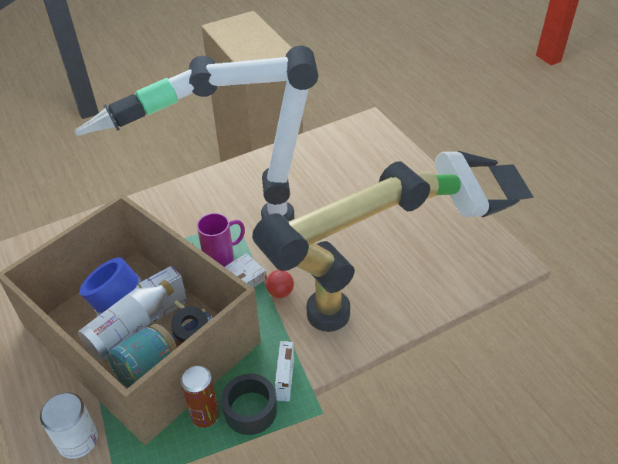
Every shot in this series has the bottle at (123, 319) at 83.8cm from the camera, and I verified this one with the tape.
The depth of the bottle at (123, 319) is 83.8cm.
